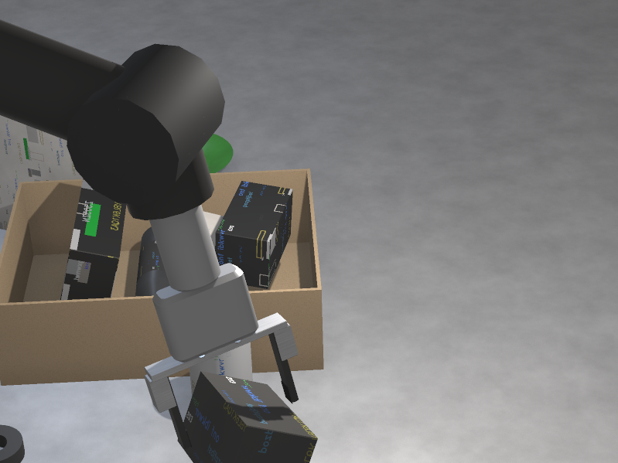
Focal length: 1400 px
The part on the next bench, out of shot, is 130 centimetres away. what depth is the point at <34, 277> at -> roughly 192.8 centimetres
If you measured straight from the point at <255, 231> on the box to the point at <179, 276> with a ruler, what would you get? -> roughly 56.9 centimetres
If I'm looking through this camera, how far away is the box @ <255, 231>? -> roughly 173.4 centimetres
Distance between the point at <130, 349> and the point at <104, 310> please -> roughly 6.5 centimetres
